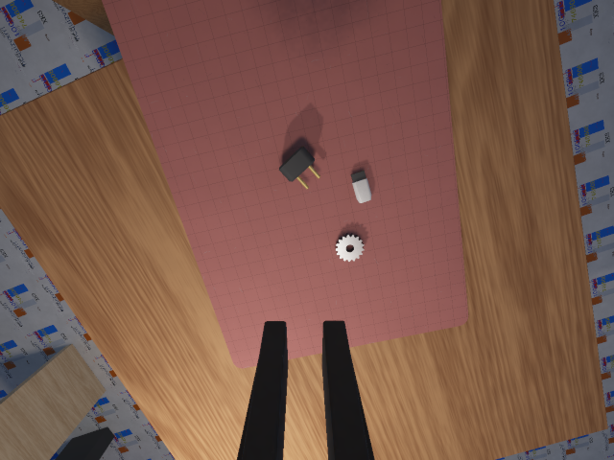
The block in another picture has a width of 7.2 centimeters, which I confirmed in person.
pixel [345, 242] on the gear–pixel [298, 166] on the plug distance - 11.7 centimeters
